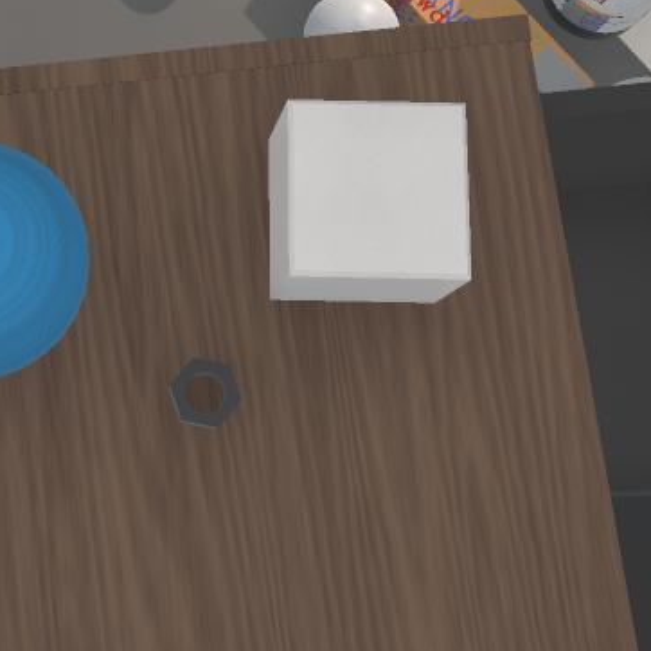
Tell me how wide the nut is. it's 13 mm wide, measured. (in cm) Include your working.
Physical size ≈ 1.3 cm (from the question)
So the width is 1.3 cm.
